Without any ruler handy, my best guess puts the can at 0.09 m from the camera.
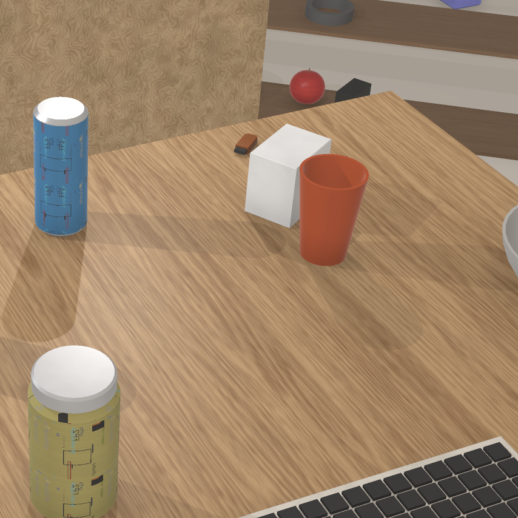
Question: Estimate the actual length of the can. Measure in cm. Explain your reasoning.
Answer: Distance from the camera ≈ 127.4 cm
Endpoints: (60, 97), (60, 236)
Span in pixels = 236 − 97 = 139 px
Focal length ≈ 1300 px
Real span = distance from the camera × span in pixels ÷ focal length = 127.4 × 139 ÷ 1300 = 13.6 cm
